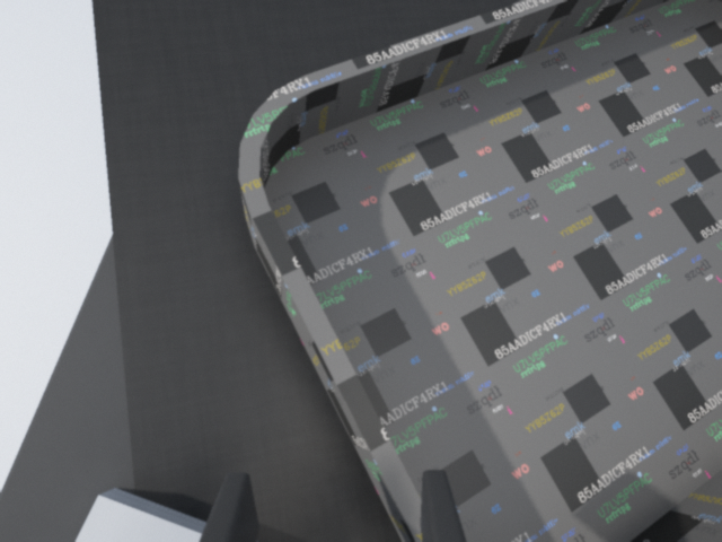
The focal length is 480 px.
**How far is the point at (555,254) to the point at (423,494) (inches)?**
5.3 inches

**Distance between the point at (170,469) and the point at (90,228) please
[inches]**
32.6 inches

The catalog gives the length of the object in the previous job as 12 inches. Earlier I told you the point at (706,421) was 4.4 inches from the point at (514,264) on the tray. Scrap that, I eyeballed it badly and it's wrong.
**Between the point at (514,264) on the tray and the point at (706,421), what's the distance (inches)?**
4.1 inches

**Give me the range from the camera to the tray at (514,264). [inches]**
8.3 inches

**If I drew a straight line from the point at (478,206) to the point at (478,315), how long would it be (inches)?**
2 inches

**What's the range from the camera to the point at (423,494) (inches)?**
4.8 inches

